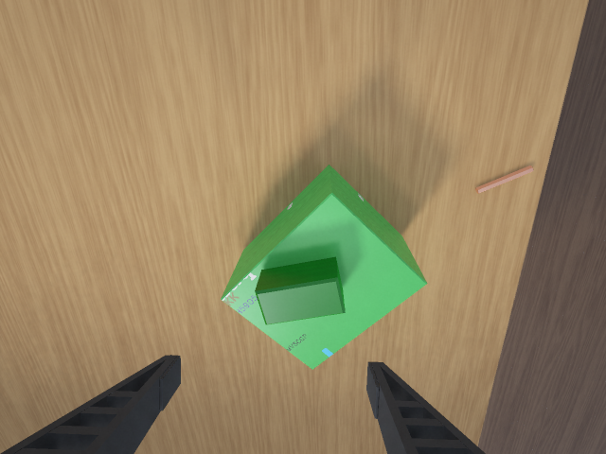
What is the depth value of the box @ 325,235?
It's roughly 210mm from the lens.
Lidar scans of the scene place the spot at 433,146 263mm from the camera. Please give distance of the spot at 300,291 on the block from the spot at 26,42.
Straight line: 269mm.
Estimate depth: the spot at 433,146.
263mm.
